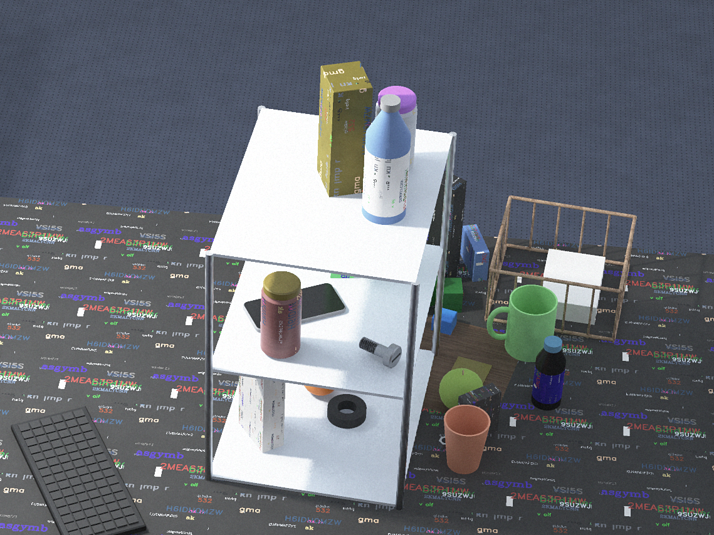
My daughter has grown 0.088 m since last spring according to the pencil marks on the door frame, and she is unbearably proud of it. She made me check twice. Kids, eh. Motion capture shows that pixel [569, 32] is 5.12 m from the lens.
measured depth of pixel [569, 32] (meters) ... 5.12
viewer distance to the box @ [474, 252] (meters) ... 3.45
